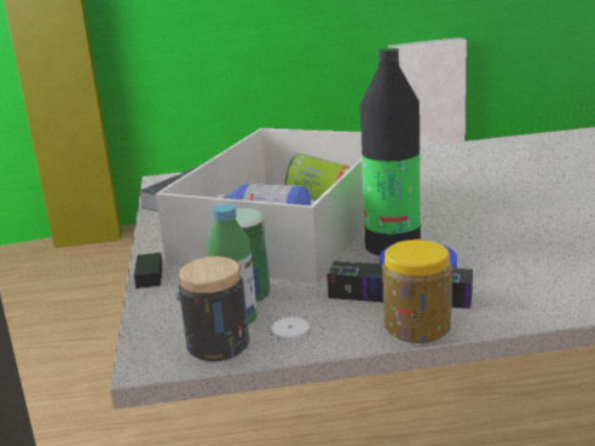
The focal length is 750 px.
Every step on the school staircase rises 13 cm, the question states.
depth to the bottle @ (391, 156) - 109.8 cm
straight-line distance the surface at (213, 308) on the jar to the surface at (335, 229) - 32 cm
